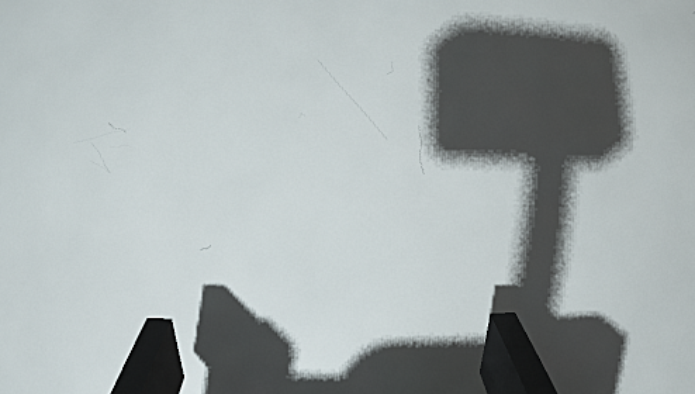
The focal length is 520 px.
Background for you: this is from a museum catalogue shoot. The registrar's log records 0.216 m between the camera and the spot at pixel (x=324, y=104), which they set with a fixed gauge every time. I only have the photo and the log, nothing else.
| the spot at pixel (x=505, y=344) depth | 0.151 m. |
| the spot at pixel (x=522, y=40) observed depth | 0.221 m. |
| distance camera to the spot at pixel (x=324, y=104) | 0.216 m. |
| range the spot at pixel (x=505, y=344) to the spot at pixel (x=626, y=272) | 0.084 m. |
